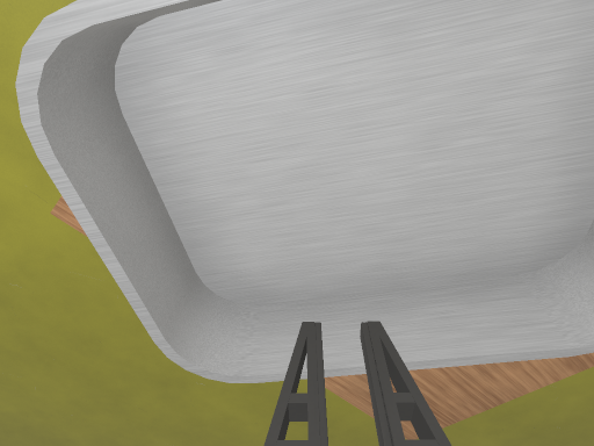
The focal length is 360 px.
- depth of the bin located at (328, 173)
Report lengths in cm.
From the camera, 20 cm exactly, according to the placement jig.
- 20 cm.
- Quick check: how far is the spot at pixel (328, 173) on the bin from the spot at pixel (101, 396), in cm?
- ~31 cm.
